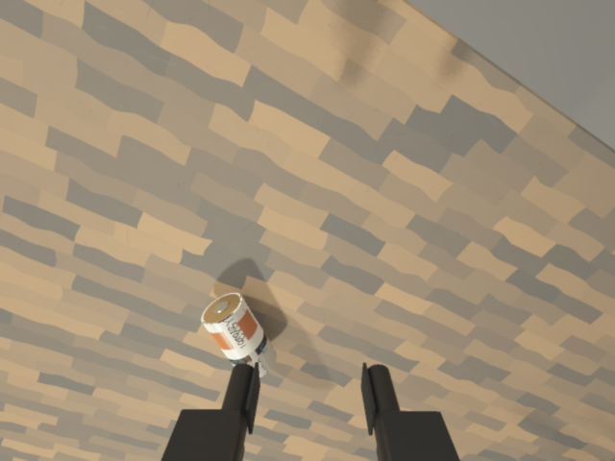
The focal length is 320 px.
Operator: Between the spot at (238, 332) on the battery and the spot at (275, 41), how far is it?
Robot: about 186 mm
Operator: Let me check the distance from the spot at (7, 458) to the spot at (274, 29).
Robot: about 486 mm
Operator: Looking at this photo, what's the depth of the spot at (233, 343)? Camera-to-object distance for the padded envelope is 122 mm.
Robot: about 228 mm
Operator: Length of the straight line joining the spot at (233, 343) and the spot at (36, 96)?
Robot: about 194 mm
